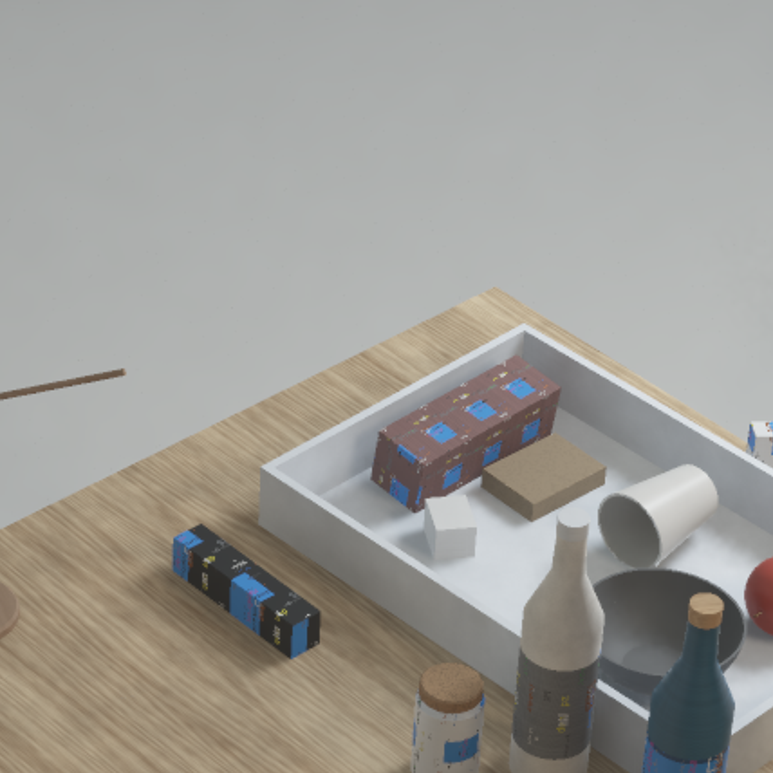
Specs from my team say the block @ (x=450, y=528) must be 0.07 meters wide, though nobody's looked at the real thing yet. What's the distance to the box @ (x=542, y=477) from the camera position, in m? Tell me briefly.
It's 3.59 meters away.
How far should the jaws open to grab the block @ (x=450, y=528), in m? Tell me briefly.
Just about 0.05 meters.
